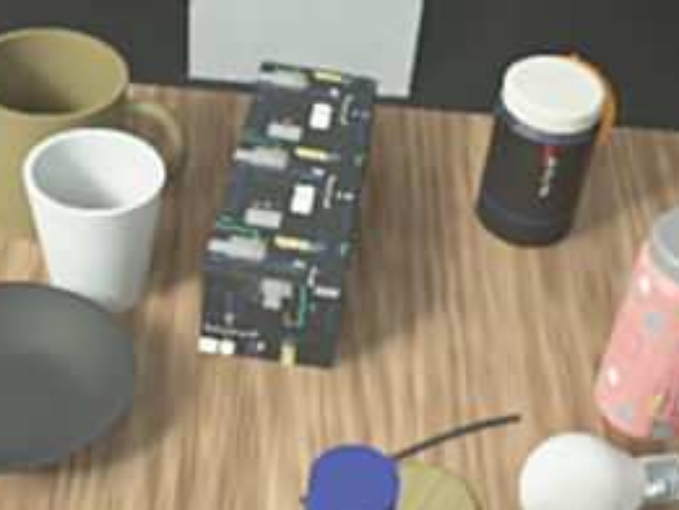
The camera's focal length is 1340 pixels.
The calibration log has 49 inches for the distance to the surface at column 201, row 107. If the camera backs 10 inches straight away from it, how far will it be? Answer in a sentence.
That comes to 59 inches.

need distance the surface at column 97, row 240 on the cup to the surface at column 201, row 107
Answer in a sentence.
It comes to 11.8 inches.

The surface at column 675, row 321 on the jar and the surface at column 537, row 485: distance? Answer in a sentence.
It comes to 5.9 inches.

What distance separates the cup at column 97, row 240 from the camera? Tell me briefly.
Depth: 38.4 inches.

